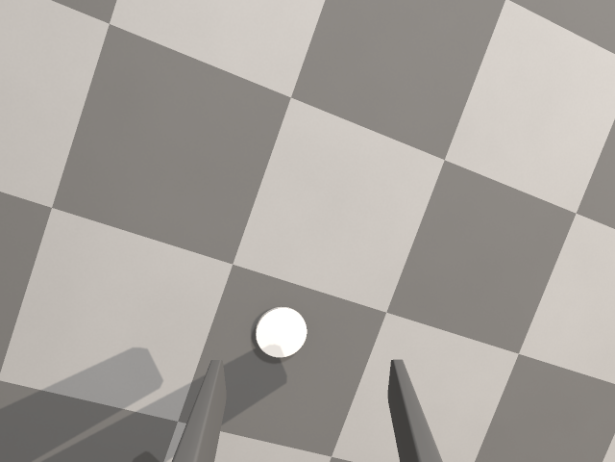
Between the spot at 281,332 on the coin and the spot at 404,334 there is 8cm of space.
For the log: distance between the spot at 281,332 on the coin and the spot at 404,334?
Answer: 8cm
